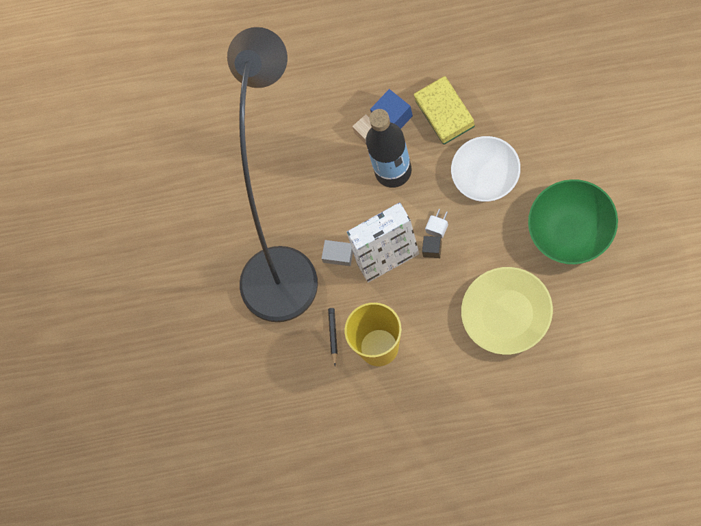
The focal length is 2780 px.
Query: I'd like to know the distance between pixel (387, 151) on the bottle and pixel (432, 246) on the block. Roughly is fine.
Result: 18cm
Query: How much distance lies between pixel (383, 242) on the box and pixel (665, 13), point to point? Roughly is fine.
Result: 63cm
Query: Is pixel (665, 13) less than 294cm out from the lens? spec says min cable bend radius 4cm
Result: nope
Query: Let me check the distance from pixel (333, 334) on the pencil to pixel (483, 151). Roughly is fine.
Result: 38cm
